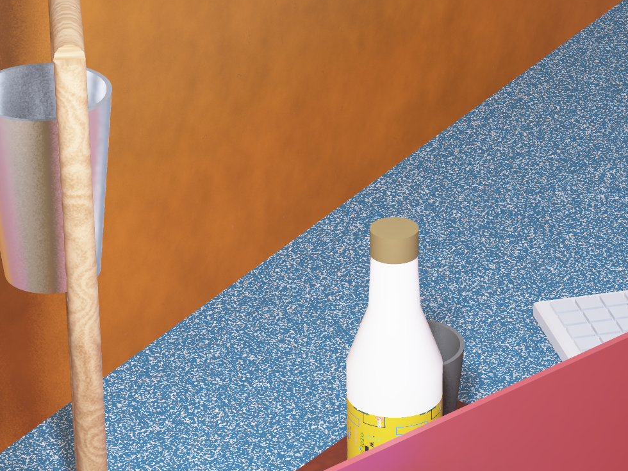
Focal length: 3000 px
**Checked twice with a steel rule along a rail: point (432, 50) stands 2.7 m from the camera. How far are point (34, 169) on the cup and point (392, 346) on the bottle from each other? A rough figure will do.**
A straight line from point (34, 169) on the cup to point (392, 346) on the bottle would be 0.3 m long.

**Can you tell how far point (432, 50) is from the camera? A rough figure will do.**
The camera is separated from point (432, 50) by 2.7 m.

